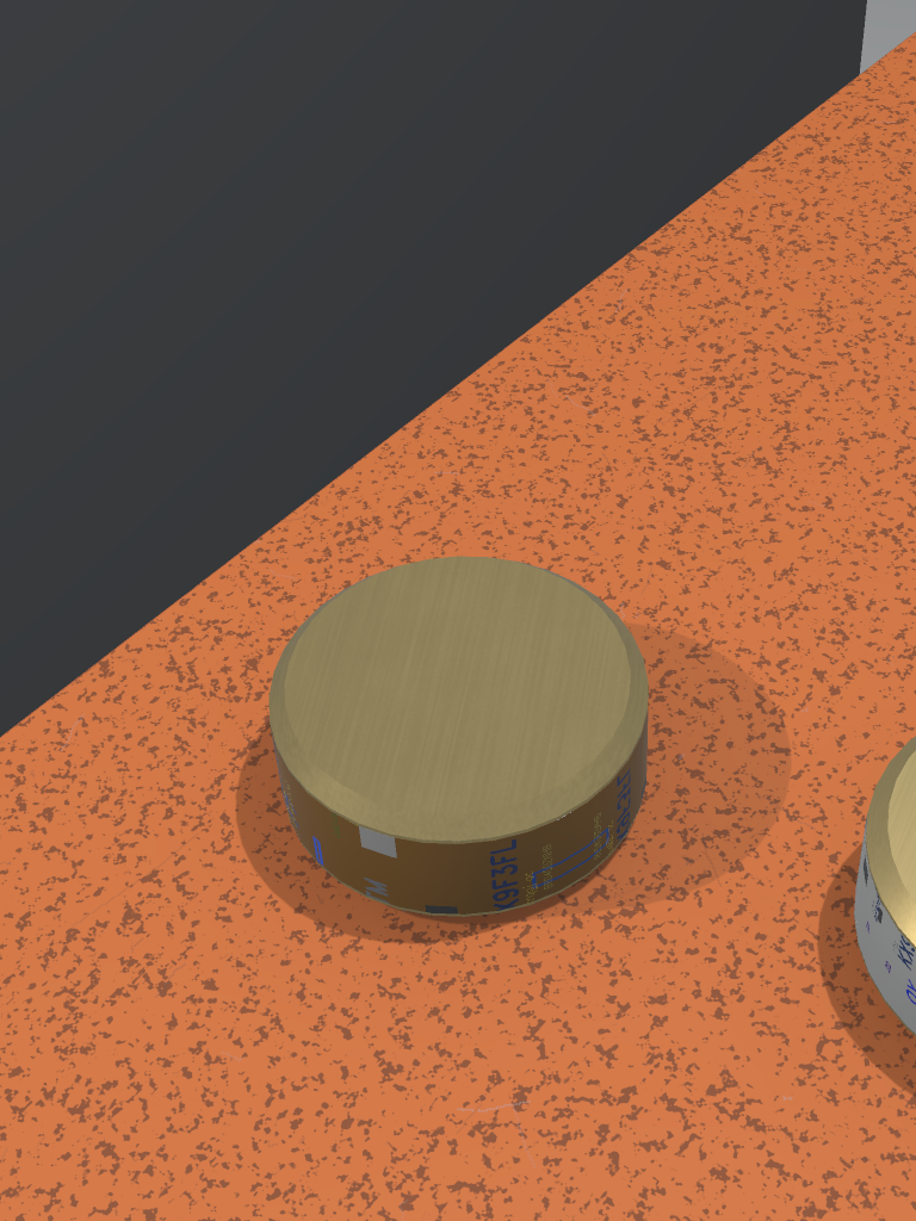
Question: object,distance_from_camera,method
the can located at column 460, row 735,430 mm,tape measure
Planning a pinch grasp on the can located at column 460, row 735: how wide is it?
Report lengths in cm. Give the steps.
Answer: Distance = 43.0 cm (your figure)
Opposite edges: (272, 736), (647, 736)
Size in pixels = 647 − 272 = 375 px
Focal length ≈ 1990 px
Actual size = distance × size in pixels / focal length = 43.0 × 375 / 1990 = 8.1 cm
